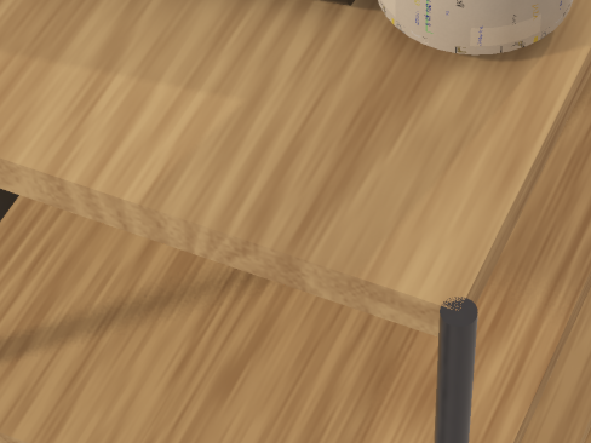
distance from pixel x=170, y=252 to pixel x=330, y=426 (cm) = 11
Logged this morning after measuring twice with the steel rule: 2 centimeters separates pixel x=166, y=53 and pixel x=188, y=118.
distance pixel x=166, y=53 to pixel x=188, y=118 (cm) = 2
